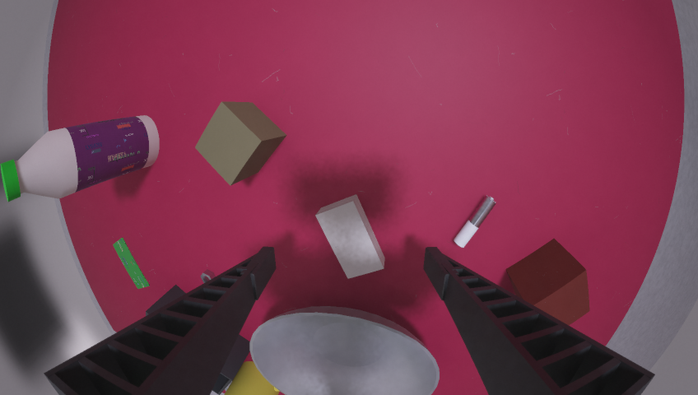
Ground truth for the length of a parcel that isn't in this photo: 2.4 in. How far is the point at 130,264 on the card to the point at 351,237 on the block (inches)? About 14.6 in.
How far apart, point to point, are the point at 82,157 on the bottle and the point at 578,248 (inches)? About 17.6 in.
